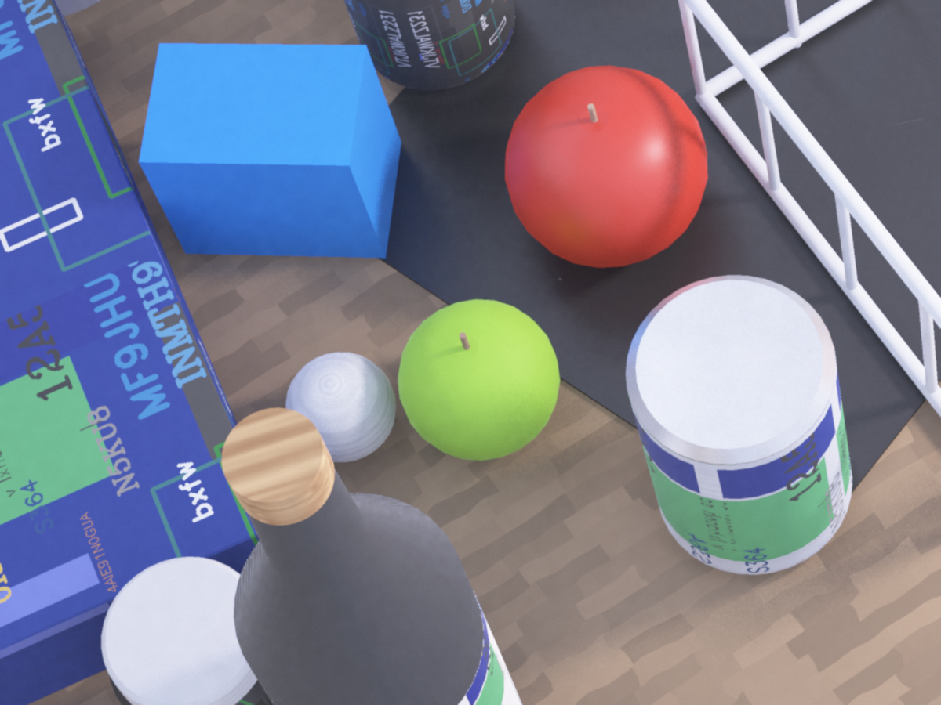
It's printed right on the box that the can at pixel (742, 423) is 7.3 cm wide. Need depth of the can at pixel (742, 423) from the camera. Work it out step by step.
True size ≈ 7.3 cm (from the question)
Edge pixels: (640, 439), (842, 410)
Size in the image = √((842 - 640)² + (439 - 410)²) = 204 px
Focal length ≈ 3240 px
Depth = focal length · true size / size in the image = 3240 · 7.3 / 204 = 115.9 cm
